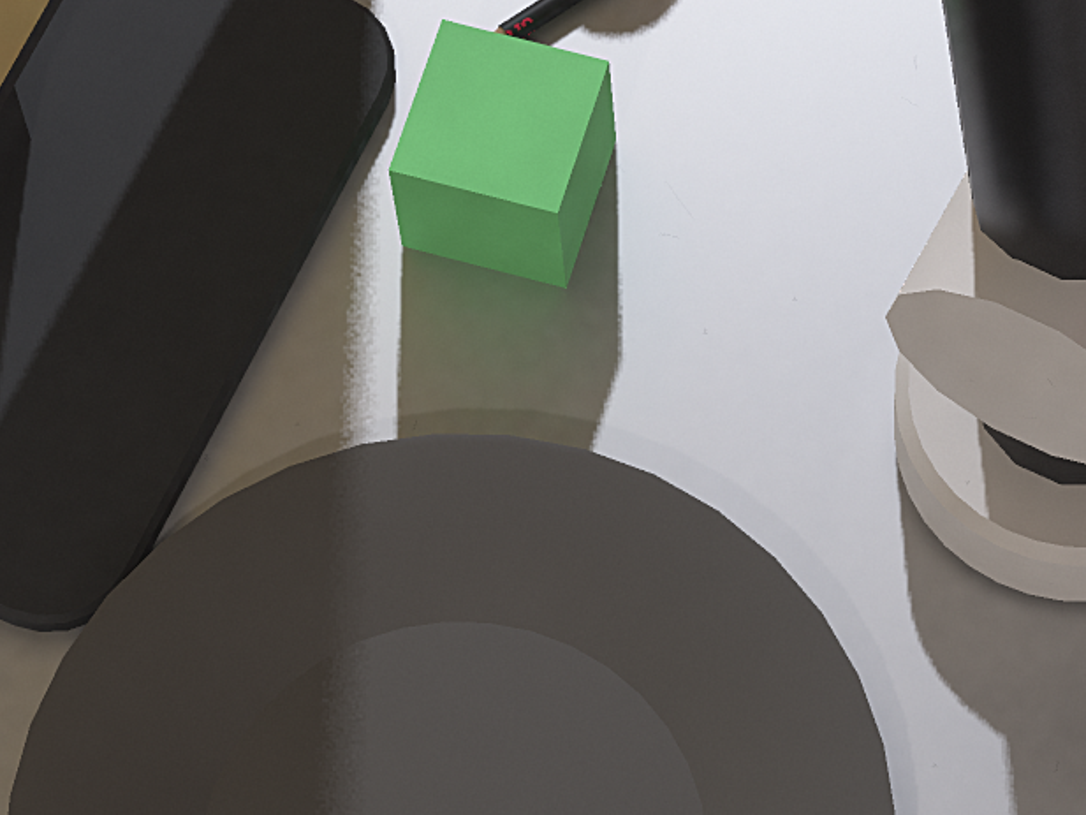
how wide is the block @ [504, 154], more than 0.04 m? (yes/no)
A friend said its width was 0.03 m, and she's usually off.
yes
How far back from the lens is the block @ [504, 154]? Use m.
1.56
